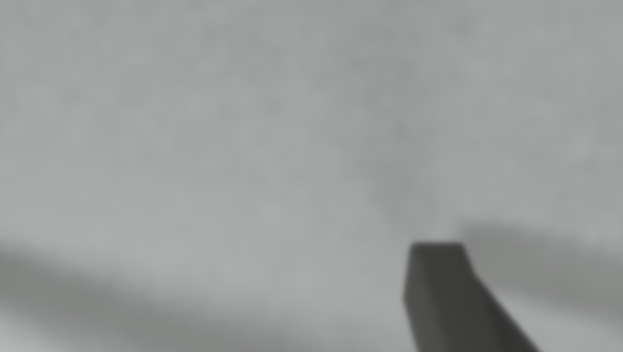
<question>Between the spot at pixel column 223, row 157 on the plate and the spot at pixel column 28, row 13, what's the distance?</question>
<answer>Close to 2.7 cm.</answer>
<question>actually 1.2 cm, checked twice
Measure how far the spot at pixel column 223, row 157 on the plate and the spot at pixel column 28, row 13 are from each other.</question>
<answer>I get 1.2 cm.</answer>
